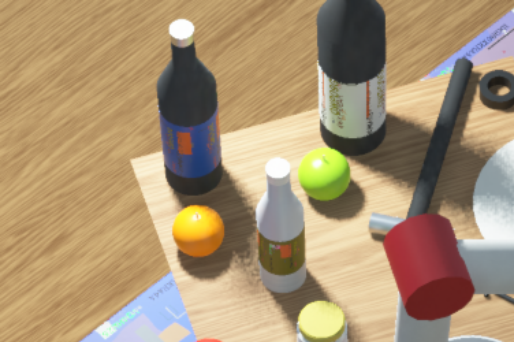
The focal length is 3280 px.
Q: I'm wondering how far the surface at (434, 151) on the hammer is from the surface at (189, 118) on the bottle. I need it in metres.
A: About 0.35 meters, straight-line.
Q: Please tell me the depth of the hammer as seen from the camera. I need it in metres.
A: Around 4.31 meters.
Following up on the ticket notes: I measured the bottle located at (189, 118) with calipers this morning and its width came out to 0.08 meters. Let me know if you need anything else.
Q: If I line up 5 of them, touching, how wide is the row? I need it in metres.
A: That would be 0.4 meters.
